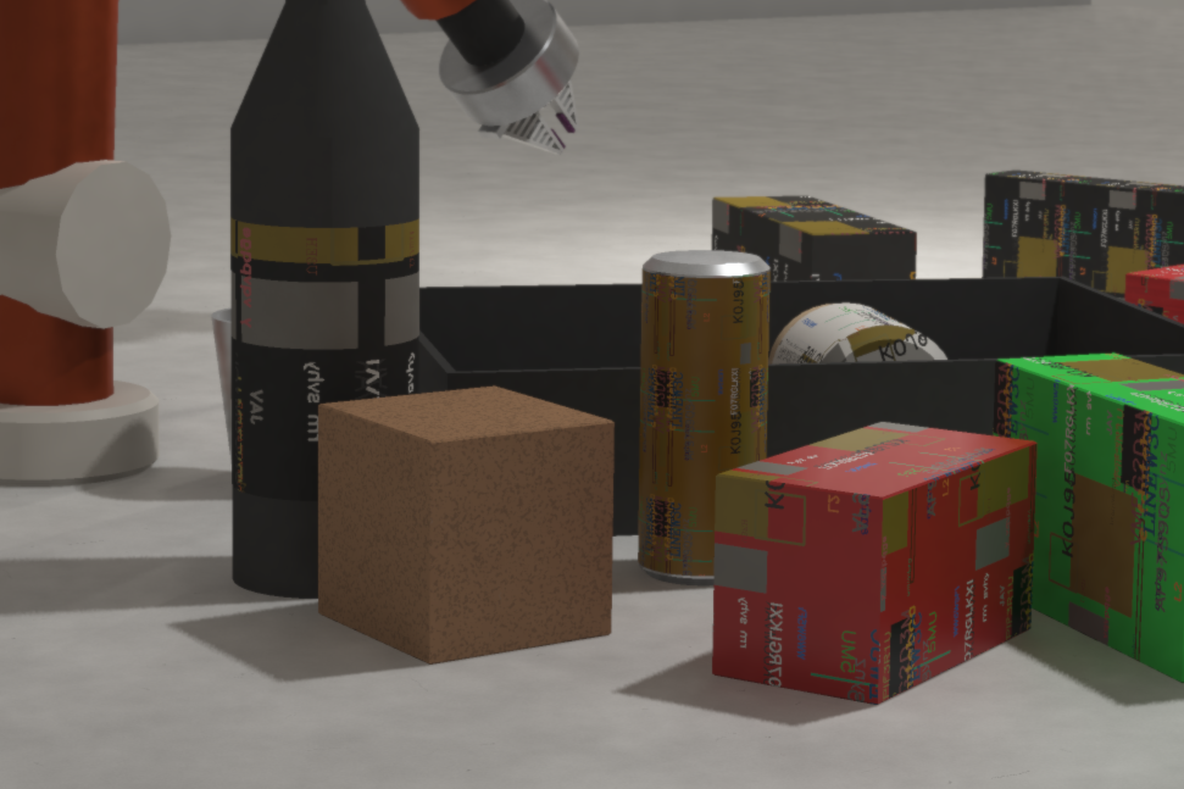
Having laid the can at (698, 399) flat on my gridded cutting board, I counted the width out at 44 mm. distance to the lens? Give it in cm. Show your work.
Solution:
Actual span = 4.4 cm (given)
Endpoints: (641, 416), (766, 418)
Span in pixels = √((766 − 641)² + (418 − 416)²) = 125 px
Focal length ≈ 2900 px
Depth = focal length × actual span ÷ span in pixels = 2900 × 4.4 ÷ 125 = 102.1 cm
